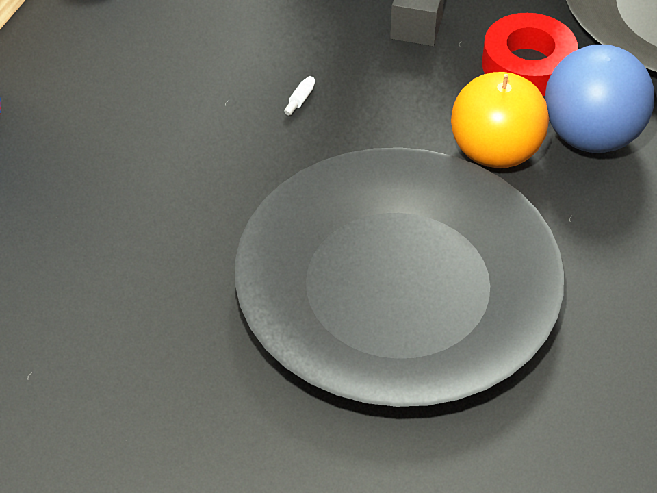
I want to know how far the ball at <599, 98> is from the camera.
It's 80.8 centimetres away.
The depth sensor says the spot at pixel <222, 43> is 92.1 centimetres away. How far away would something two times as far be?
Going by the figure you gave, it's 184.2 centimetres.
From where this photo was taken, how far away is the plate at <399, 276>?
78.9 centimetres.
